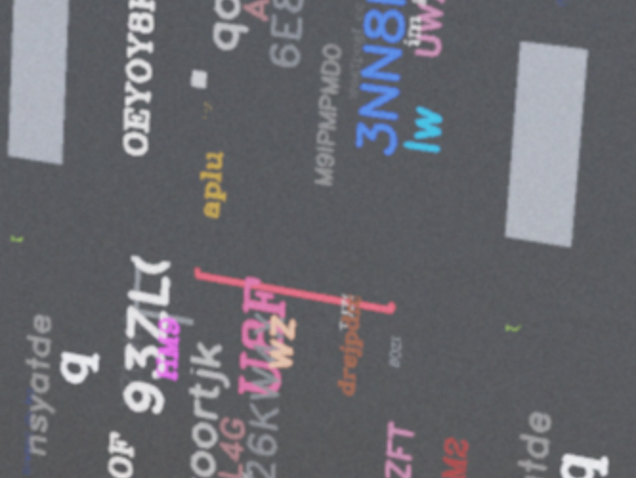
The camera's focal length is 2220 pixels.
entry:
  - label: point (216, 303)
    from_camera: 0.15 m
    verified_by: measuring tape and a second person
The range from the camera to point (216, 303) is 0.15 m.
